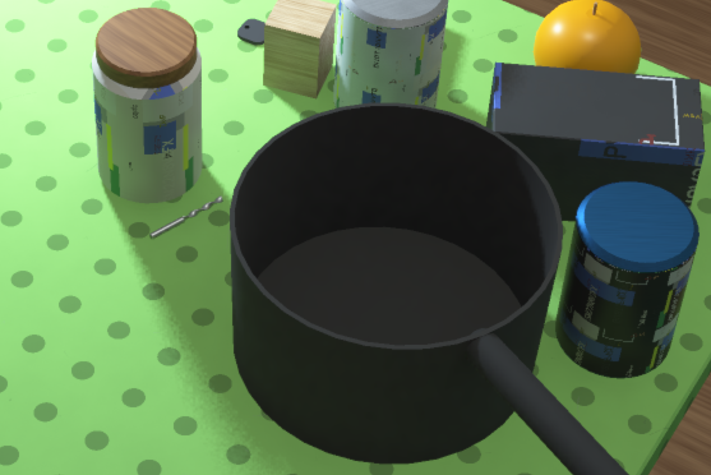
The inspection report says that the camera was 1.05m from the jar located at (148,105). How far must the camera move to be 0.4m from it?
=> It works out to 0.65m.
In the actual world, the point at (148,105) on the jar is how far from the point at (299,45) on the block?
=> Measured in 3D, the distance from the point at (148,105) on the jar to the point at (299,45) on the block is 0.13m.
